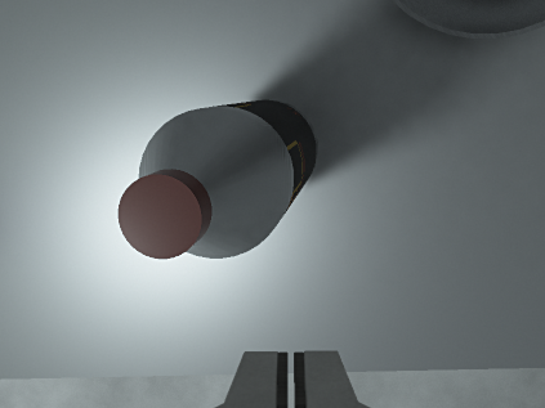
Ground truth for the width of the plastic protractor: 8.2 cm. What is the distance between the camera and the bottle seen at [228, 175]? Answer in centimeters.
23.1 cm
